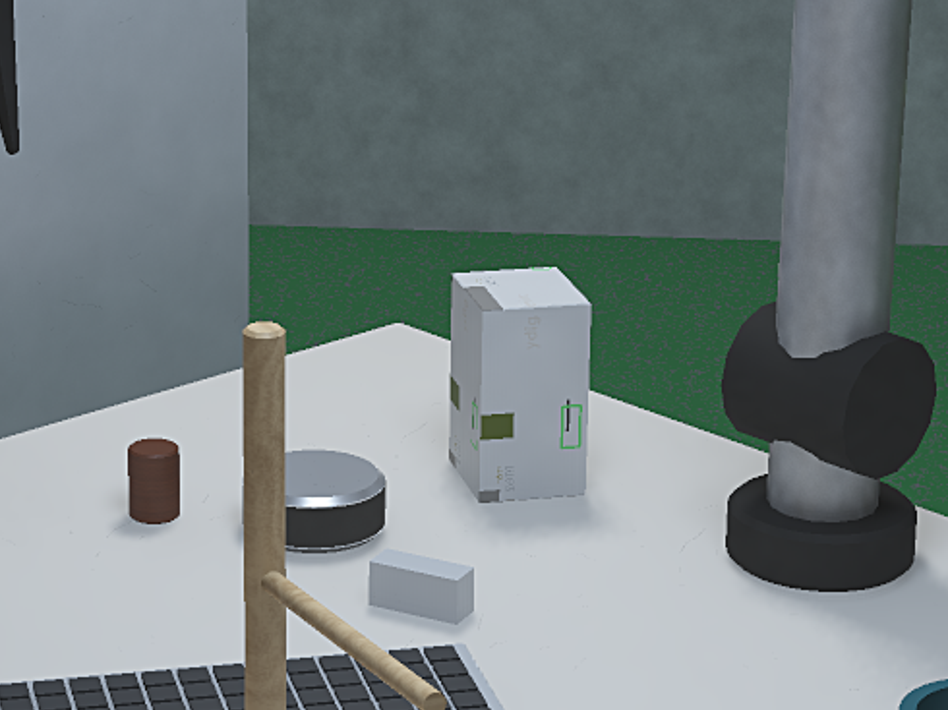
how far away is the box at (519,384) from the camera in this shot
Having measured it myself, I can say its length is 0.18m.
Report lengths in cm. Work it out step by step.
True span = 18.0 cm, as given
Endpoints: (518, 500), (521, 270)
Span in pixels = sqrt((521 - 518)**2 + (500 - 270)**2) = 230 px
Focal length ~ 3090 px
Distance = focal length * true span / span in pixels = 3090 * 18.0 / 230 = 241.8 cm
